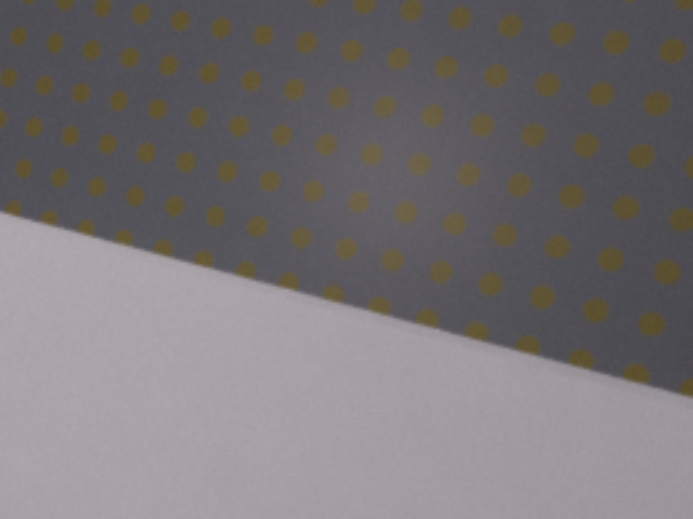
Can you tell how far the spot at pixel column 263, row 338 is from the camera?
Maybe 22cm.
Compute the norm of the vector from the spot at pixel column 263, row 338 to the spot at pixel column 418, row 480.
Roughly 4.6cm in a straight line.
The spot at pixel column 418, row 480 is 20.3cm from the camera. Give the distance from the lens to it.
Depth: 20.3cm.
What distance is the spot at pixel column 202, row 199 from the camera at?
The camera is 110.9cm from the spot at pixel column 202, row 199.
